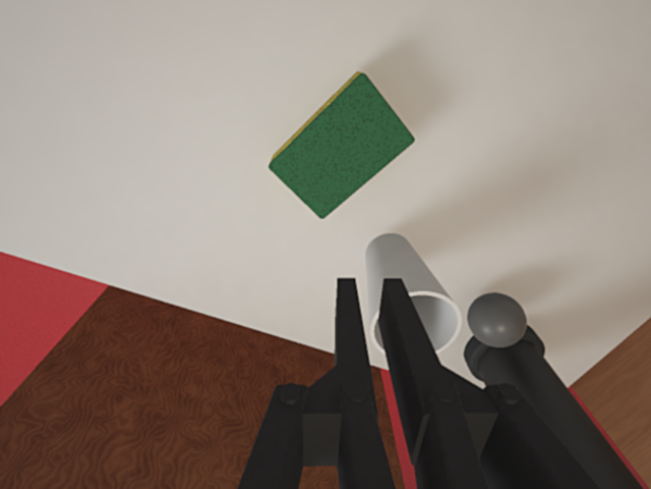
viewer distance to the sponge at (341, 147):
26.2cm
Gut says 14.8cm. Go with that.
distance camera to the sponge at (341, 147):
26.2cm
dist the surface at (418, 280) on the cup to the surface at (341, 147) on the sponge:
11.8cm
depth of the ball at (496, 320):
33.4cm
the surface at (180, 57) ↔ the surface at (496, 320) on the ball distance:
36.3cm
